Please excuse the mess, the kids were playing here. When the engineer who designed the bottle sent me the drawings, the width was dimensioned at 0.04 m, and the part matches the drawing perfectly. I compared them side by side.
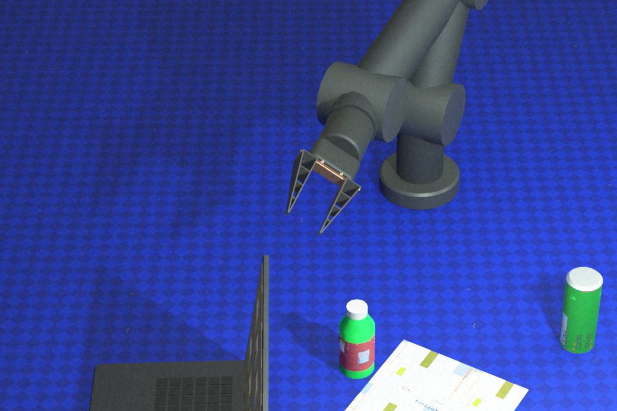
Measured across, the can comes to 0.04 m.
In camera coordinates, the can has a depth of 1.77 m.
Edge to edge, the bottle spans 0.04 m.
